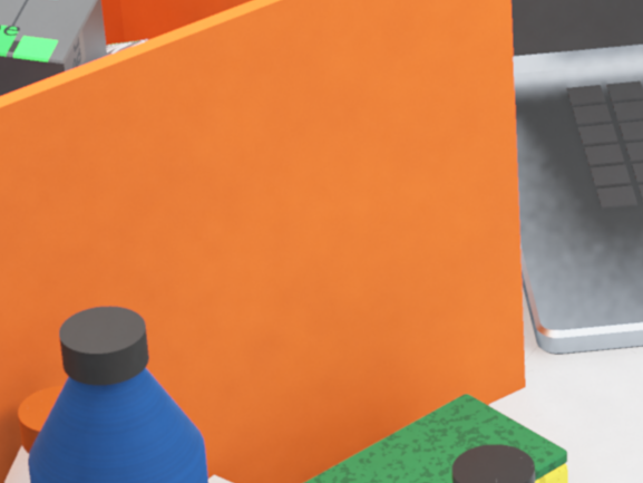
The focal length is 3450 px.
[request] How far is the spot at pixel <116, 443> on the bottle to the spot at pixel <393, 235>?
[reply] 216 mm
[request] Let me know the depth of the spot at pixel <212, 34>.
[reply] 1265 mm
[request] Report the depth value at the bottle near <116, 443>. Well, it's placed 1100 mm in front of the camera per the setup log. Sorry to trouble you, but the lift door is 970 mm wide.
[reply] 1100 mm
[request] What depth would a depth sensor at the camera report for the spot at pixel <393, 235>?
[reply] 1266 mm
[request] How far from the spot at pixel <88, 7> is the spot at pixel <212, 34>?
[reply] 116 mm
